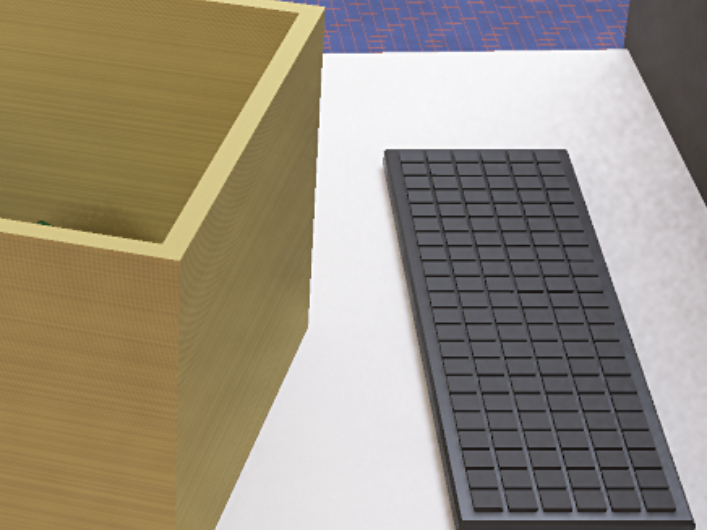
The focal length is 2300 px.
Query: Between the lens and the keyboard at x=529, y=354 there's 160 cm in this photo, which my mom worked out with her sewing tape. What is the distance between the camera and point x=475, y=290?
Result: It's 166.9 cm away.
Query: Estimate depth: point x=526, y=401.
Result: 155 cm from the camera.
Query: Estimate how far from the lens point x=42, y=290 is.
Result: Depth: 126.5 cm.
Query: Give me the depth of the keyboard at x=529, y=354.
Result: Depth: 160 cm.
